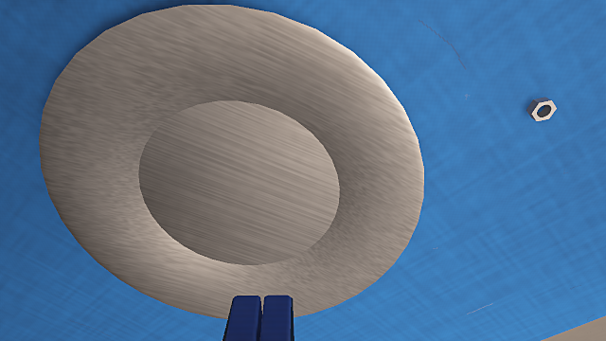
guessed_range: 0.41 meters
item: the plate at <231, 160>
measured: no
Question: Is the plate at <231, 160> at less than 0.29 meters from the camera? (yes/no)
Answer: yes

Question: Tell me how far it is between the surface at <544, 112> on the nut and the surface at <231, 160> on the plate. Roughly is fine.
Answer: roughly 0.16 meters

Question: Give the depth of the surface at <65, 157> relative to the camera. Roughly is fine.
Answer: Somewhere near 0.16 meters.

